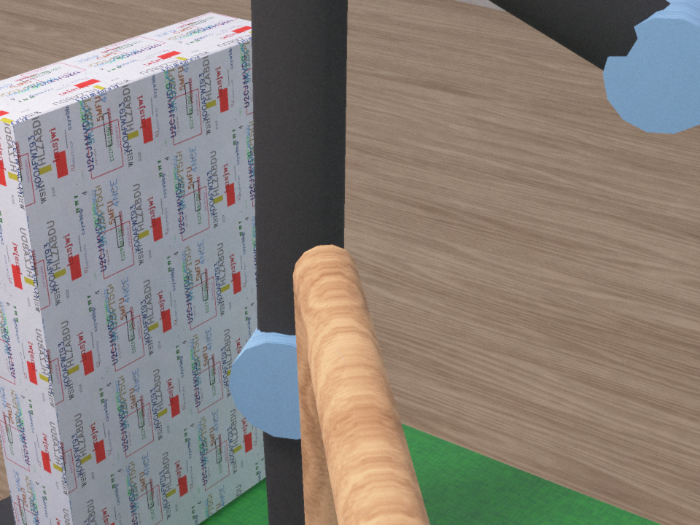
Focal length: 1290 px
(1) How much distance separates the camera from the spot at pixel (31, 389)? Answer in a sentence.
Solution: It's about 70.7 cm away.
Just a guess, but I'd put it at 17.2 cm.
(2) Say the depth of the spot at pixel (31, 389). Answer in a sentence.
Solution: Its depth is about 70.7 cm.
